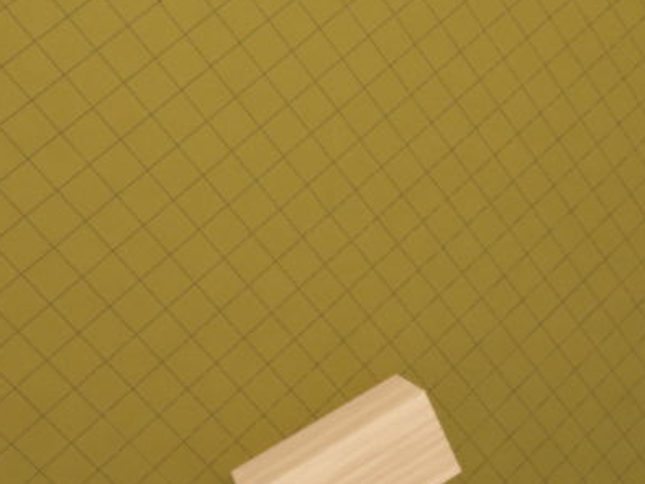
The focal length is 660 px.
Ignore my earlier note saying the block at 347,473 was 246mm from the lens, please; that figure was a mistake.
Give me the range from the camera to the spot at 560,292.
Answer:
287mm
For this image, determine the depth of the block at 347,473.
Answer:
234mm
